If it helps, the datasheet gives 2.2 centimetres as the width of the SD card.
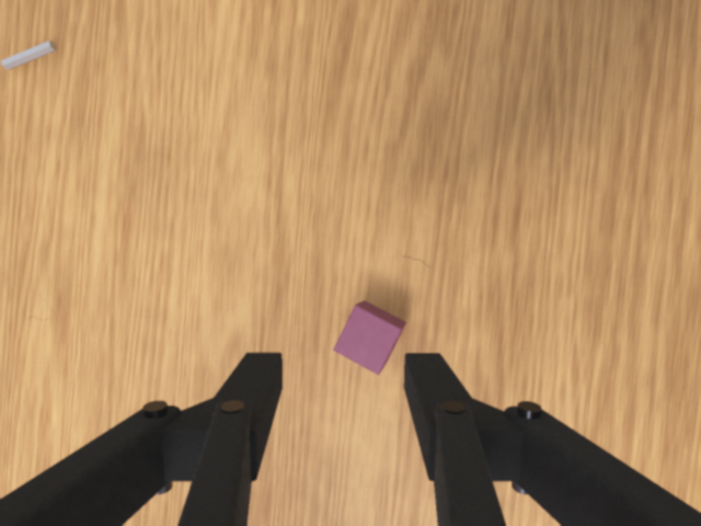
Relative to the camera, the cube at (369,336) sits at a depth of 20 centimetres.
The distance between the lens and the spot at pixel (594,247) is 20.3 centimetres.
